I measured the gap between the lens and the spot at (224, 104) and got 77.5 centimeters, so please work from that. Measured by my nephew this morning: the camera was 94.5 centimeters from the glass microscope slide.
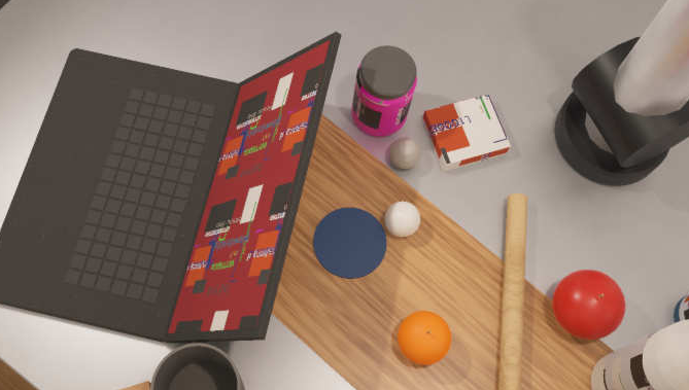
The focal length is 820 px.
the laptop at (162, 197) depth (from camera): 73.9 centimeters.
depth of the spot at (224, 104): 77.5 centimeters.
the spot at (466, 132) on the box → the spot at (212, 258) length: 26.5 centimeters.
